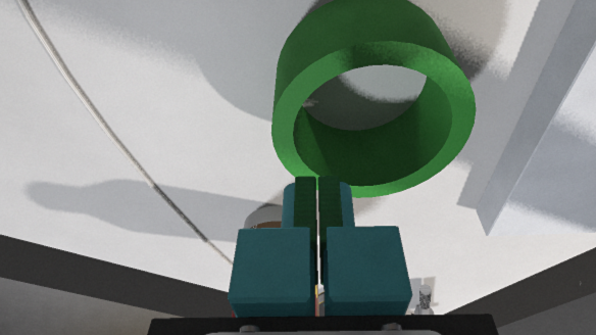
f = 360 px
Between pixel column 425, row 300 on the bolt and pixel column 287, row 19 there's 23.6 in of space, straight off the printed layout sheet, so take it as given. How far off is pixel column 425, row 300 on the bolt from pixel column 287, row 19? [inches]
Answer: The 3D distance between pixel column 425, row 300 on the bolt and pixel column 287, row 19 comes to 23.6 in.
